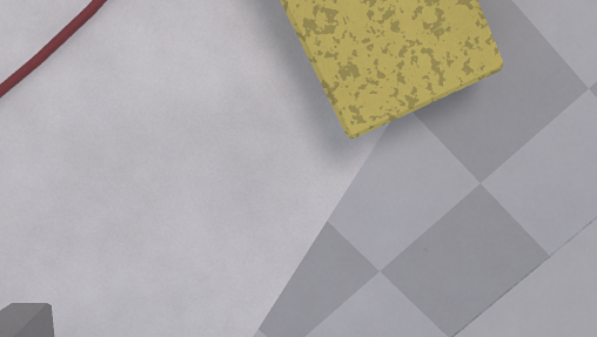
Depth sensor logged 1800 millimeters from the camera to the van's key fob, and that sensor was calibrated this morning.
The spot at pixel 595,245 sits 1003 millimeters from the camera.
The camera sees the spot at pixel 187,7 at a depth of 260 millimeters.
